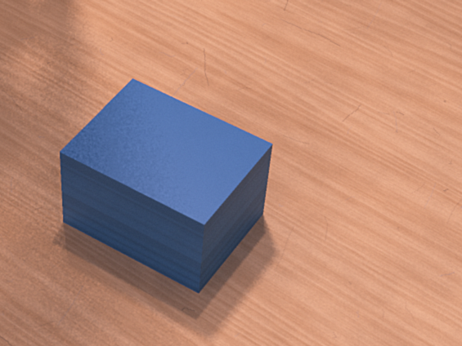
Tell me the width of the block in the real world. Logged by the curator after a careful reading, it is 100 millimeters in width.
100 millimeters.
